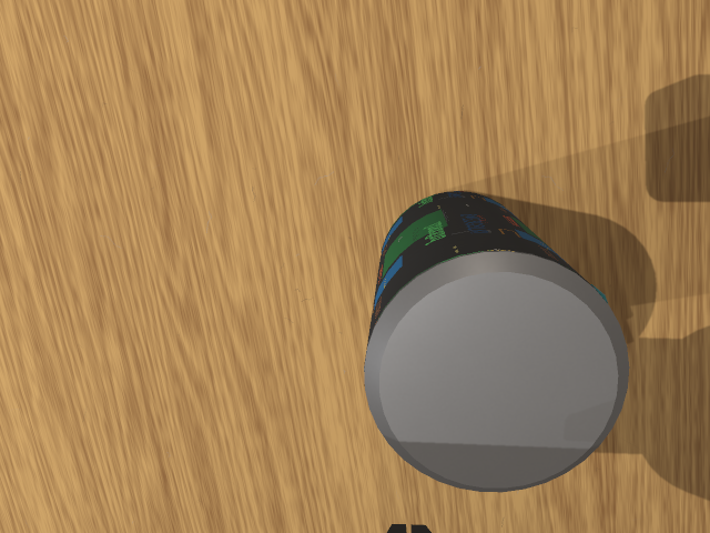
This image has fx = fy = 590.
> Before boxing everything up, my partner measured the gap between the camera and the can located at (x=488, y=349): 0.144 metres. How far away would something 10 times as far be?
1.44 metres
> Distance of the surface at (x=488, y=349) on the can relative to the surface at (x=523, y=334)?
about 0.009 metres
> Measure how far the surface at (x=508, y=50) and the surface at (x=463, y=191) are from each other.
about 0.059 metres
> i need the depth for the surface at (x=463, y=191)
about 0.25 metres
